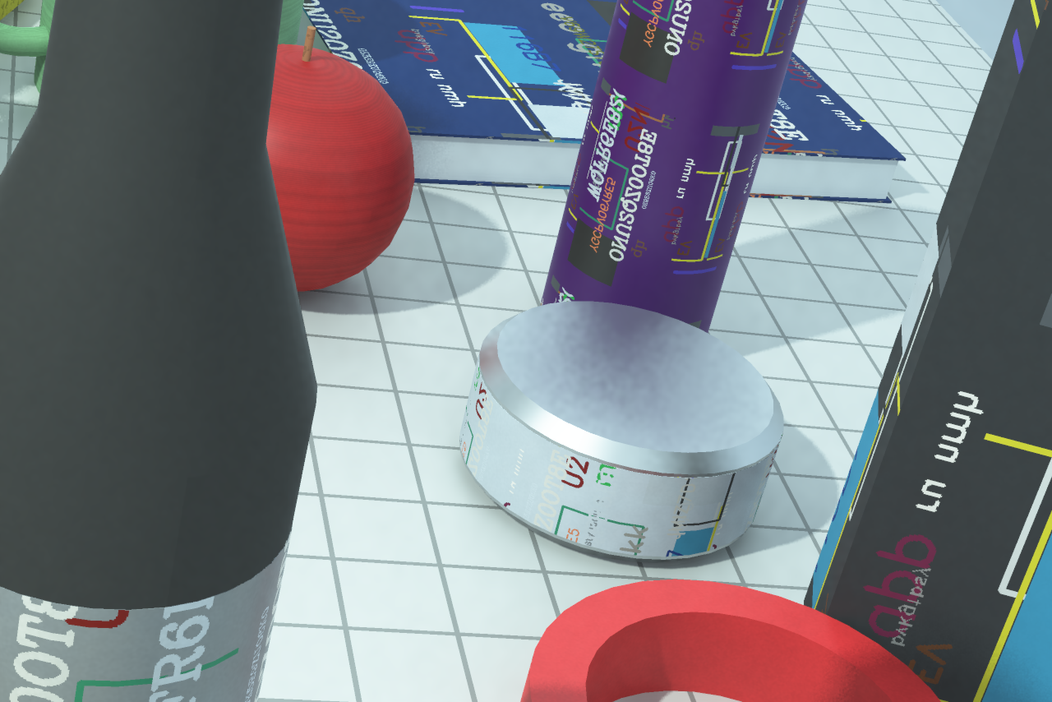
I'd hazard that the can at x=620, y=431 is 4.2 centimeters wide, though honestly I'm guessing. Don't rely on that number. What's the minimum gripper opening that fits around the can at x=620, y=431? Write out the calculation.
Depth ≈ 55.1 cm
Endpoints: (470, 391), (769, 473)
Apparent size = sqrt((769 - 470)^2 + (473 - 391)^2) = 310 px
Focal length ≈ 2070 px
Physical size = depth * apparent size / focal length = 55.1 * 310 / 2070 = 8.3 cm
